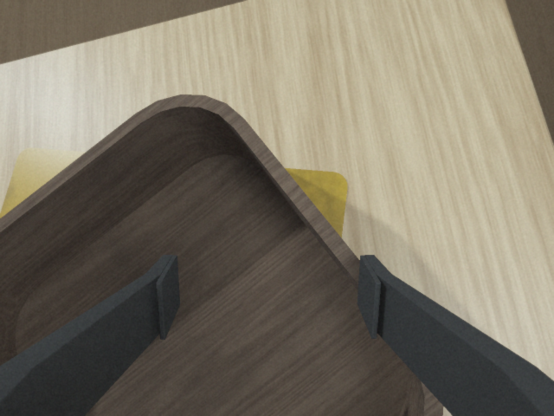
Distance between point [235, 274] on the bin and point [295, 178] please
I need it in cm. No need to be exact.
7 cm.
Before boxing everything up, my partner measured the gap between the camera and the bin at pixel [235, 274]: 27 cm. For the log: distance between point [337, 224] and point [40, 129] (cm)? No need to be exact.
25 cm.
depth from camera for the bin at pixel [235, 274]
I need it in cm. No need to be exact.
27 cm.
